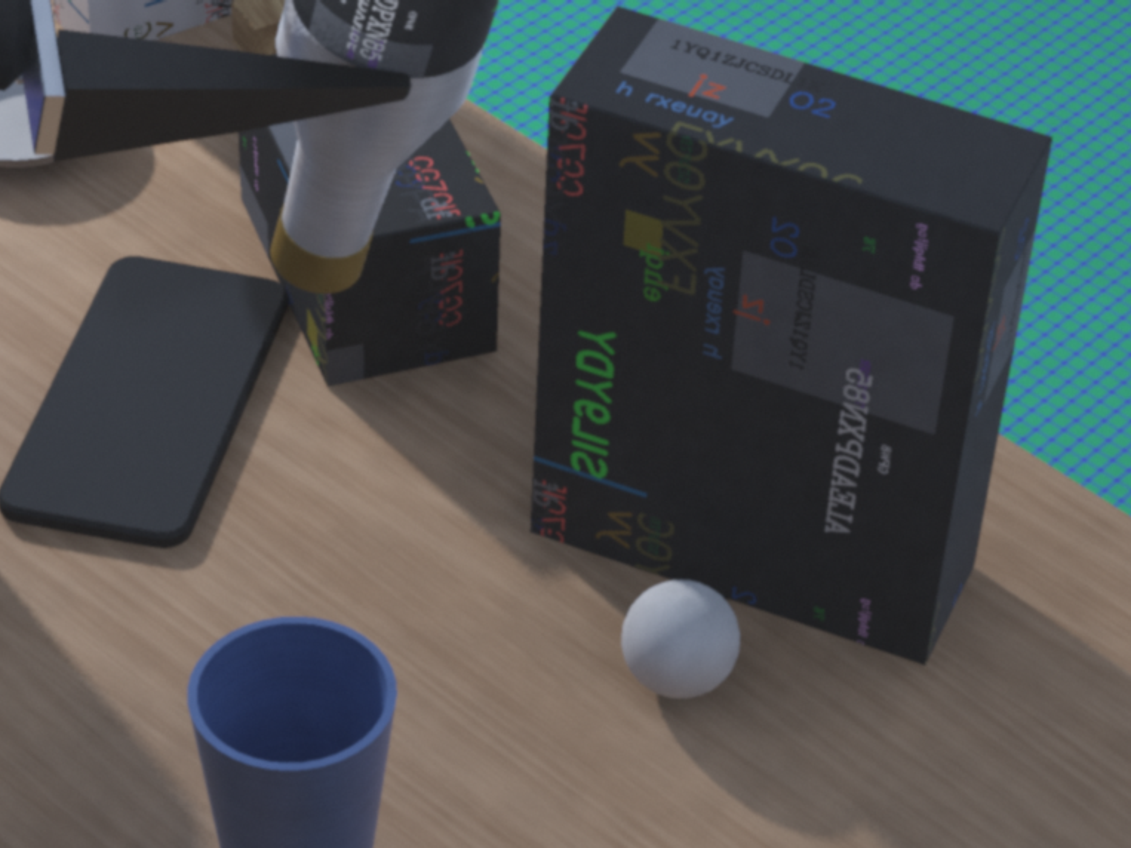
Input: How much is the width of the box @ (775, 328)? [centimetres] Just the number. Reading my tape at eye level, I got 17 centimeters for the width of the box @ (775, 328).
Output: 17
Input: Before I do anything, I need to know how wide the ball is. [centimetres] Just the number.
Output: 4.2
